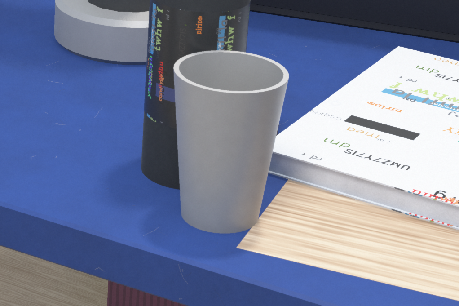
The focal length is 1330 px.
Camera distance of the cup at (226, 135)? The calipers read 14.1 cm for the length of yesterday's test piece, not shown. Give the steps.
Actual size ~ 10.5 cm
Edge pixels: (229, 51), (239, 231)
Apparent size = sqrt((239 - 229)**2 + (231 - 51)**2) = 180 px
Depth = focal length * actual size / apparent size = 1330 * 10.5 / 180 = 77.6 cm
